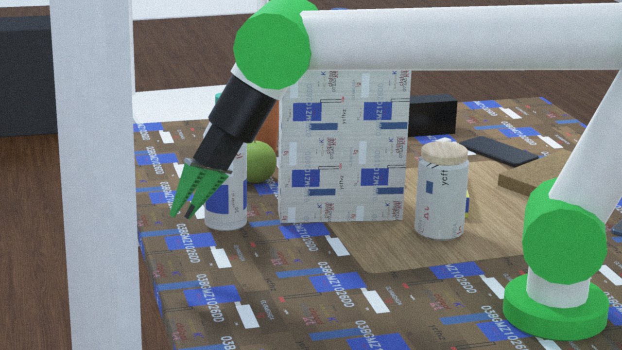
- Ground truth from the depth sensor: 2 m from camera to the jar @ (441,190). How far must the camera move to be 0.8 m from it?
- 1.2 m
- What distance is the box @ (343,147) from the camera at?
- 2.1 m
